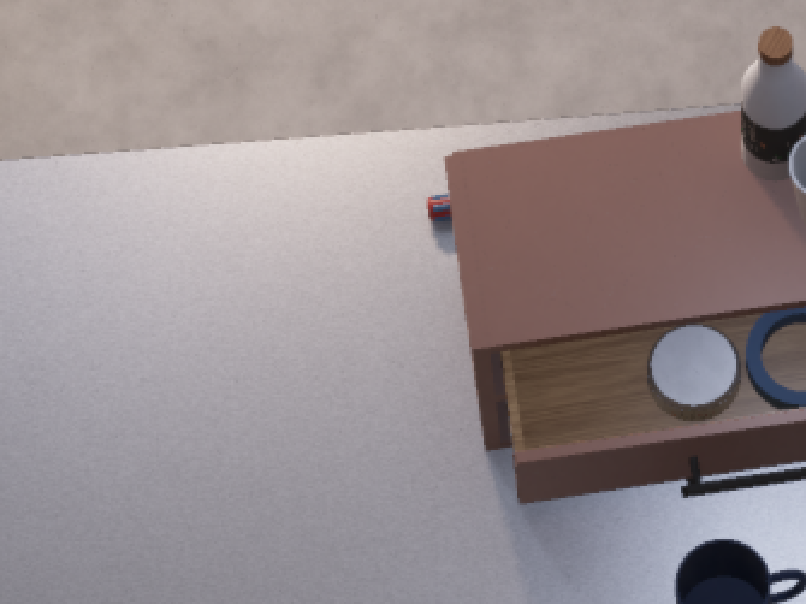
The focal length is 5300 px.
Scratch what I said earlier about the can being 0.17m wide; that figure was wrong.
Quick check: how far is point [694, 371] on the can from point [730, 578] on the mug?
I get 0.22m.

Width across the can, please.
Looks like 0.08m.

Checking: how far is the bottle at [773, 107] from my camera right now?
Somewhere near 4.65m.

